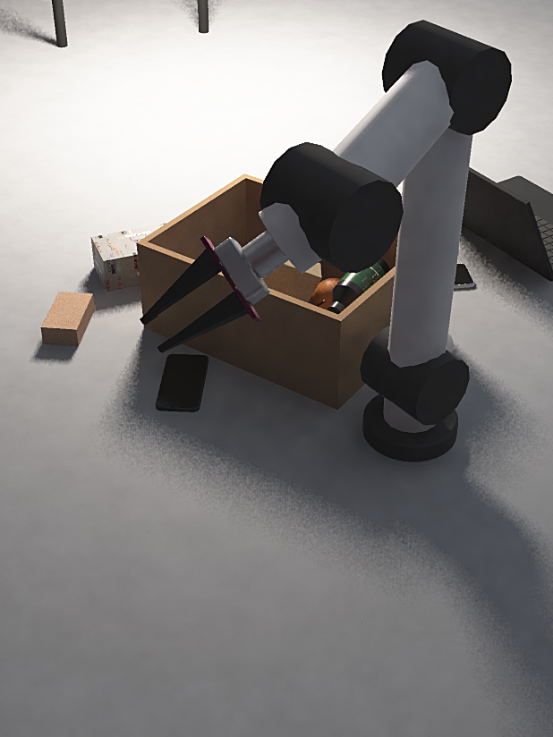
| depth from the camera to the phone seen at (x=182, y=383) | 6.2 feet |
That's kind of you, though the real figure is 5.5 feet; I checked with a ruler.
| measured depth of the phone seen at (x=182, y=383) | 5.5 feet |
